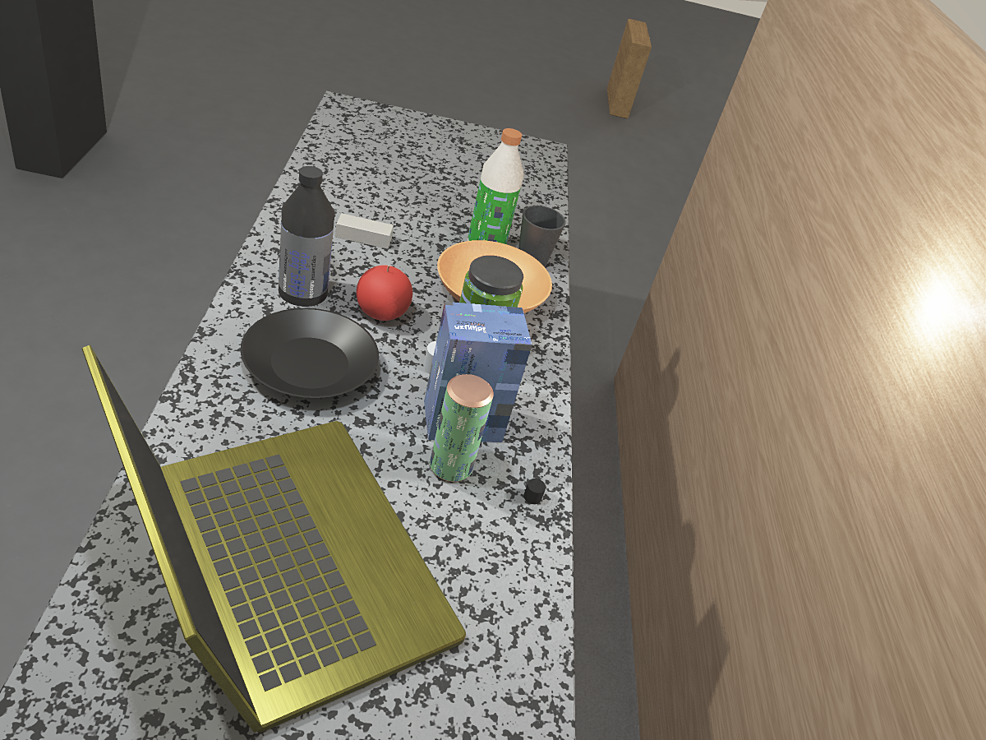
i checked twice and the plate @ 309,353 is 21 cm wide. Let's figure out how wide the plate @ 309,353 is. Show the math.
Real size = 21.0 cm (as stated)
No estimate is needed, so the answer is 21.0 cm.
